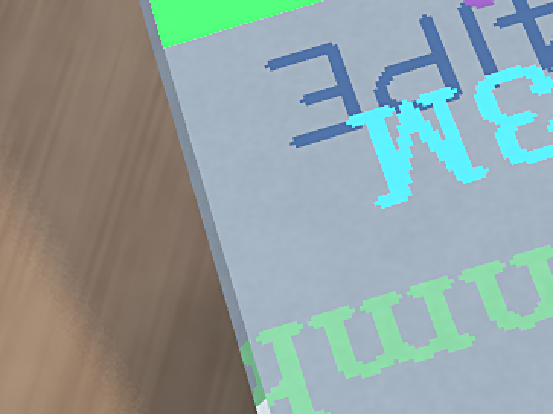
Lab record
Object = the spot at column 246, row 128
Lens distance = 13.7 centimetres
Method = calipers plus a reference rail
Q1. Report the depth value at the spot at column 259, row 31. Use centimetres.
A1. 14.2

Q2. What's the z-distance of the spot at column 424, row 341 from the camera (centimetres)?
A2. 12.4

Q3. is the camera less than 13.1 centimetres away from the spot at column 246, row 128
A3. no

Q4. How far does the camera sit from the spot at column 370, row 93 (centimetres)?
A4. 13.7

